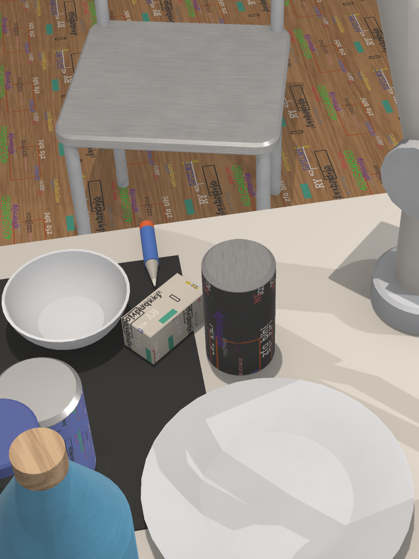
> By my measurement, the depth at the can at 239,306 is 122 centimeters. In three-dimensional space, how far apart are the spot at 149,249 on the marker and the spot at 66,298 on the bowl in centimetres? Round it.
14
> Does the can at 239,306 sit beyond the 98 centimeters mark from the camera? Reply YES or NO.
YES
